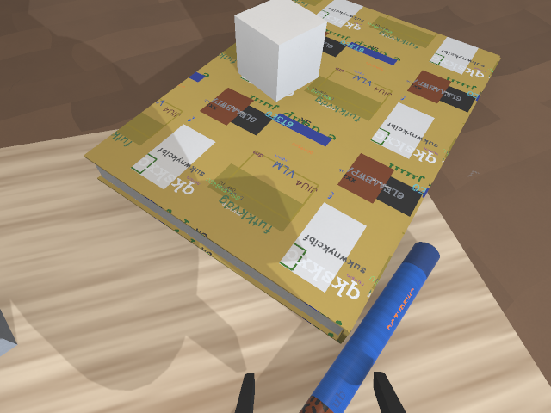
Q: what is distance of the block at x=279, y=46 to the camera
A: 162 millimetres
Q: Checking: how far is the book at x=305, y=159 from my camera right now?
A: 166 millimetres
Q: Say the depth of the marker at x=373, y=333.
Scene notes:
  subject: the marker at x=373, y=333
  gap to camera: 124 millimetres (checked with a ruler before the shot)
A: 124 millimetres
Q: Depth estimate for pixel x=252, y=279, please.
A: 144 millimetres
